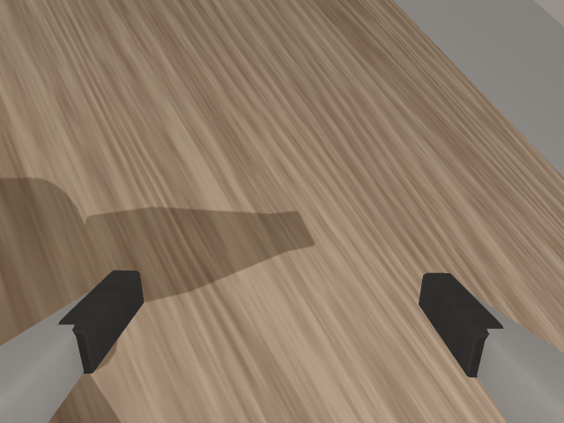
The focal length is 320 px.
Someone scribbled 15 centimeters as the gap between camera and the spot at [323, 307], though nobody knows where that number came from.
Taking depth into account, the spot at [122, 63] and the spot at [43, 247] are 10 centimeters apart.
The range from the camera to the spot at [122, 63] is 16 centimeters.
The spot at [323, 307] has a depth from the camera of 14 centimeters.
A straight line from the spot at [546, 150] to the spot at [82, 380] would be 236 centimeters long.
